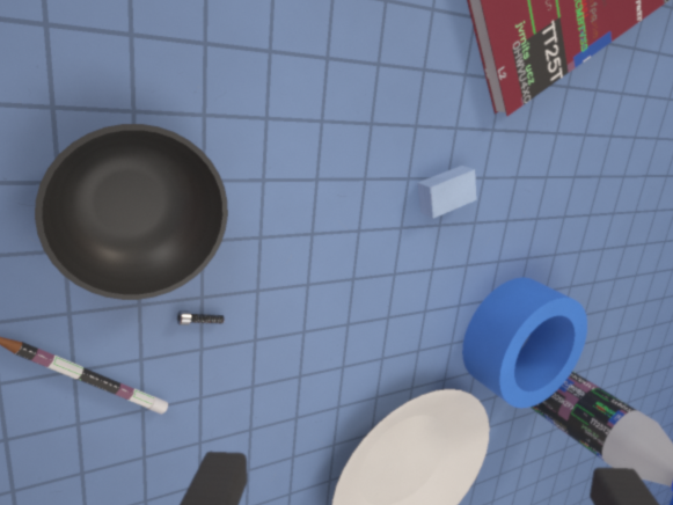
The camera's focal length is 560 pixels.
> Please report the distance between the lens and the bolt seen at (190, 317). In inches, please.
13.6 inches
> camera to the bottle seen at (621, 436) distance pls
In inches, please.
18.5 inches
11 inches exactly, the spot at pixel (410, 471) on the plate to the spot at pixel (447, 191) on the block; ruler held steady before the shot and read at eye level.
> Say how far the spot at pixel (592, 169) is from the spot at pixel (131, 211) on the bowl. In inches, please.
16 inches
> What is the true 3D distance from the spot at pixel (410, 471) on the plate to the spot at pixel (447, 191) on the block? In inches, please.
11 inches
